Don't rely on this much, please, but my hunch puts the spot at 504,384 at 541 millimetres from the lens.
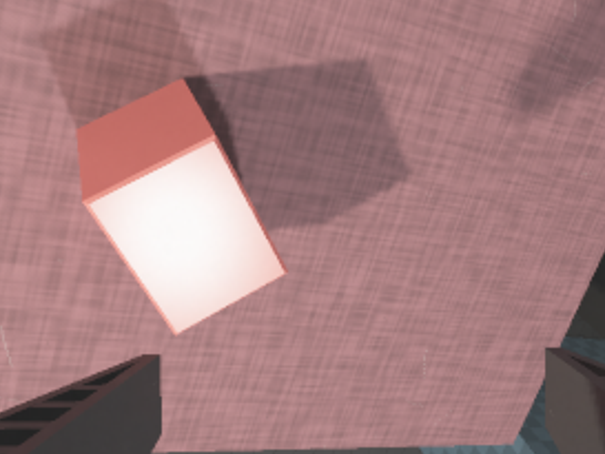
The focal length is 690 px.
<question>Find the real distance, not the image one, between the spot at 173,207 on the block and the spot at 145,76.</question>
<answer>74 millimetres</answer>
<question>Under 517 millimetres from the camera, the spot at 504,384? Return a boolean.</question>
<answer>True</answer>
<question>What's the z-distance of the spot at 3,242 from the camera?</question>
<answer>292 millimetres</answer>
